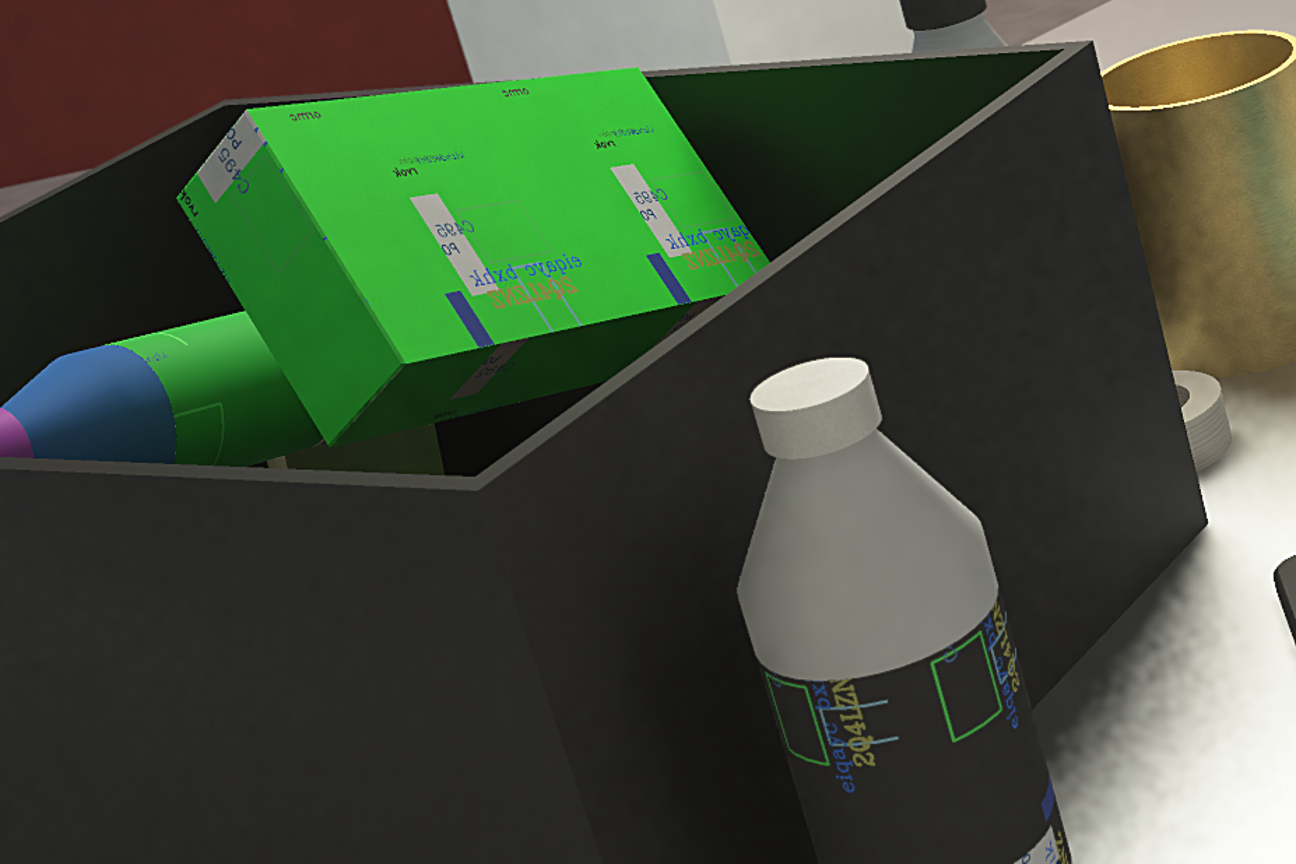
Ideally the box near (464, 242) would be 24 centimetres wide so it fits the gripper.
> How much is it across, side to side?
10.1 centimetres
